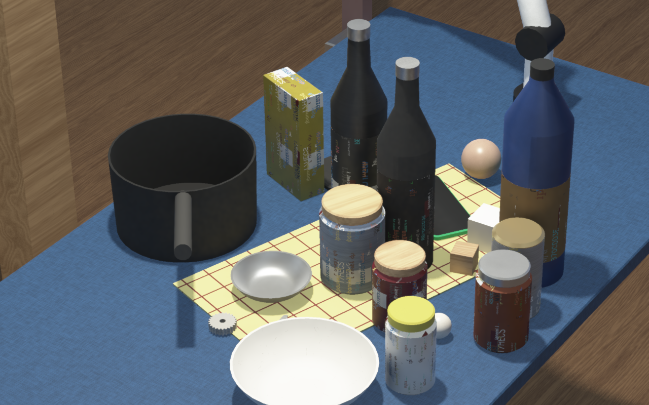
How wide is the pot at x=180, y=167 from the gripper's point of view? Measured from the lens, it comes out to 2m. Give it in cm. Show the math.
Depth = 200.0 cm (given)
Edges: (112, 195), (256, 180)
Size in the image = sqrt((256 - 112)^2 + (195 - 180)^2) = 145 px
Focal length: about 1860 px
Actual size = depth * size in the image / focal length = 200.0 * 145 / 1860 = 15.6 cm
